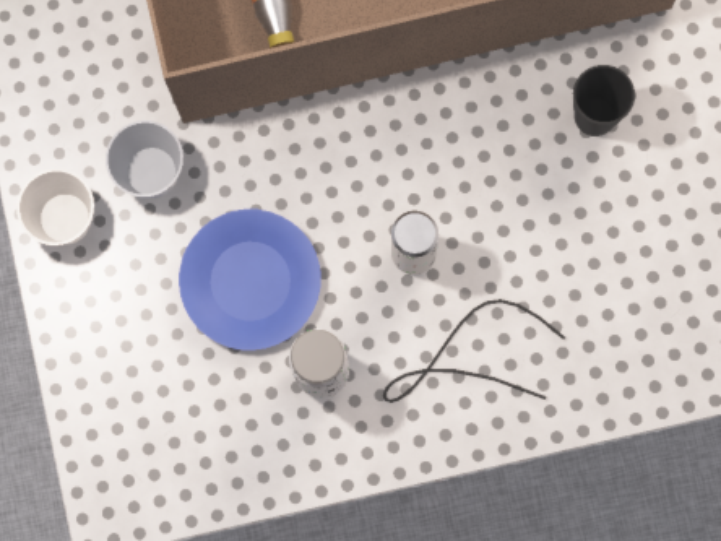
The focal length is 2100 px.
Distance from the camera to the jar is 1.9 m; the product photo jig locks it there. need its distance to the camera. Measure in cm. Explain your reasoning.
Depth = 190.0 cm (given)
So the depth is 190.0 cm.
